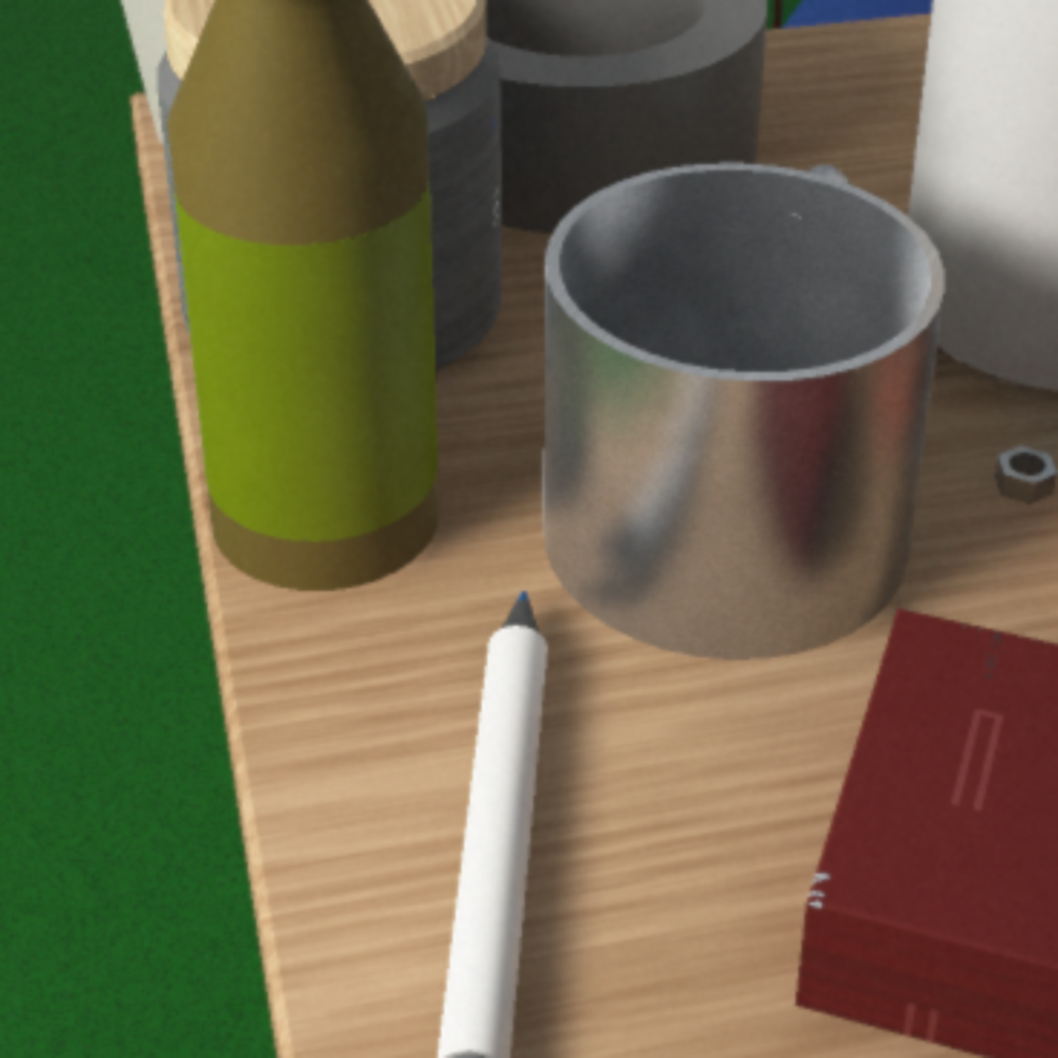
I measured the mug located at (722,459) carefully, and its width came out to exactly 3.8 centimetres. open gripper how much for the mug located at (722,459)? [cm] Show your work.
True size ≈ 3.8 cm, as given
There's nothing to calculate: the width is 3.8 cm.
